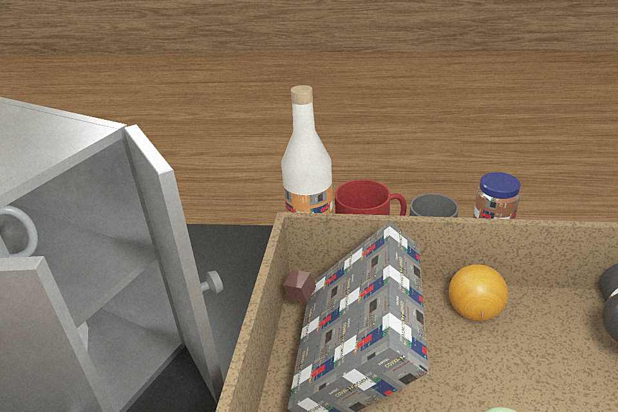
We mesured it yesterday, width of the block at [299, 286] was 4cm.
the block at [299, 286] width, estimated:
4cm
